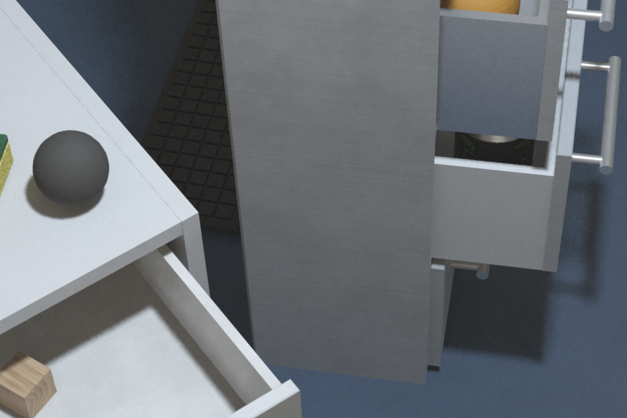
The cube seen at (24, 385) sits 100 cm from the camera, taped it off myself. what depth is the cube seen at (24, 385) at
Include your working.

Distance from the camera: about 100.0 cm (your figure)
So the depth is 100.0 cm.
